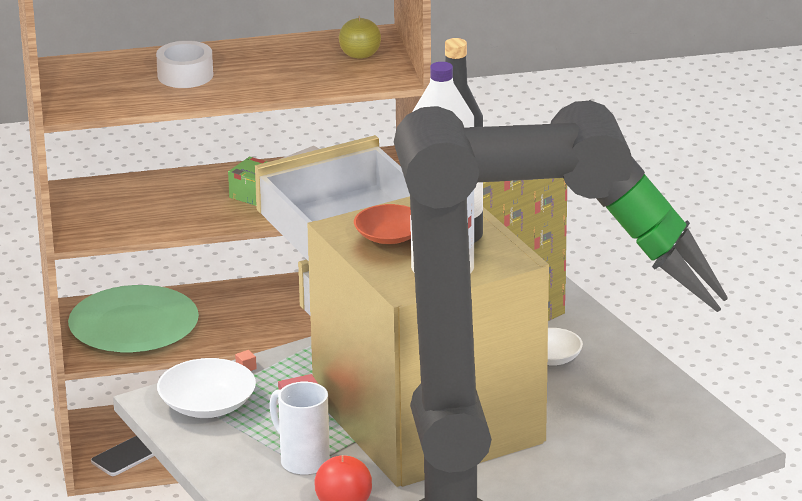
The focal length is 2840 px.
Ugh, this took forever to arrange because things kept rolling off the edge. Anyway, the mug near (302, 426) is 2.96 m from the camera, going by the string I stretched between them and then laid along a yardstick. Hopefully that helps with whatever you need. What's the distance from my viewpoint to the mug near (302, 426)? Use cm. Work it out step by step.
Distance from the camera ≈ 296.0 cm, as given
Answer: 296.0 cm
